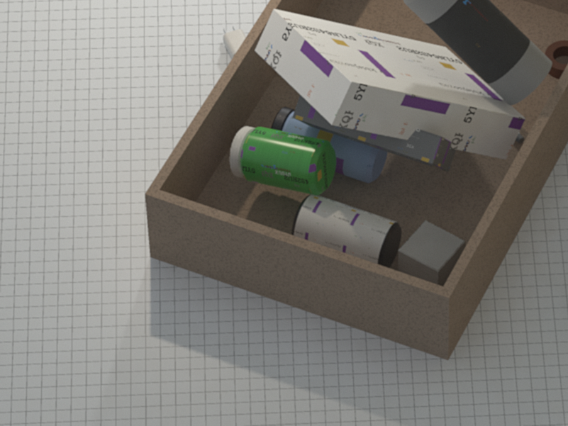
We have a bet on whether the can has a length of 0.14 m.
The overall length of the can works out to 0.13 m.
